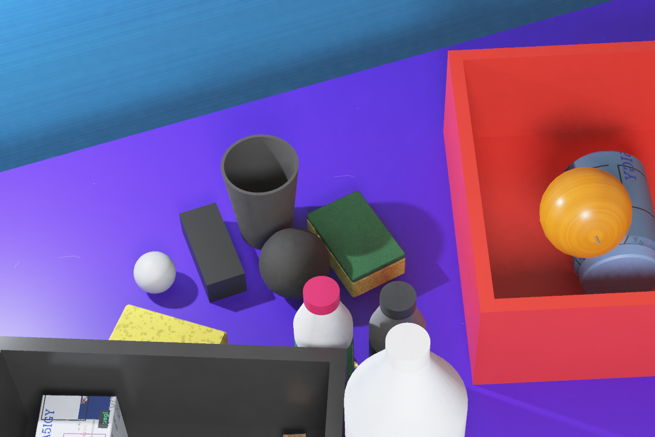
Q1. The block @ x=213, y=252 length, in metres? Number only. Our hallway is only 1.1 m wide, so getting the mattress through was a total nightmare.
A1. 0.09

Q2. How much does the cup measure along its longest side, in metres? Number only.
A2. 0.09

